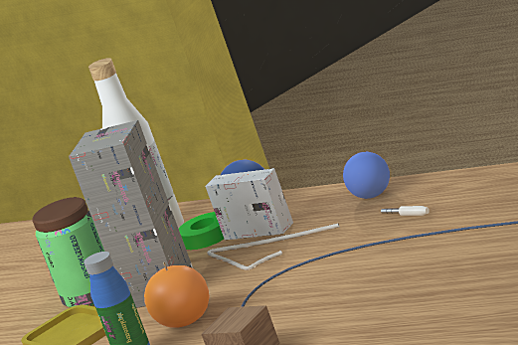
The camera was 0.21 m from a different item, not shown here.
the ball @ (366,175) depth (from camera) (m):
2.93
